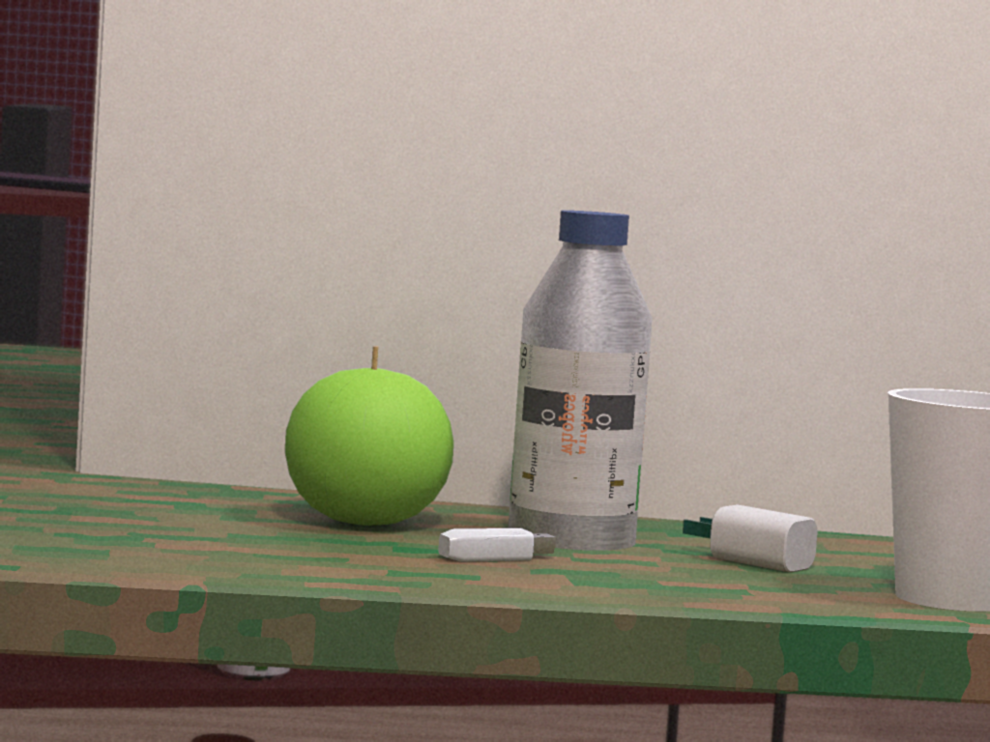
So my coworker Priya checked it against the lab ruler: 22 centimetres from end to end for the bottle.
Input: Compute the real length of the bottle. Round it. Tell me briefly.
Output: 22 centimetres end to end.
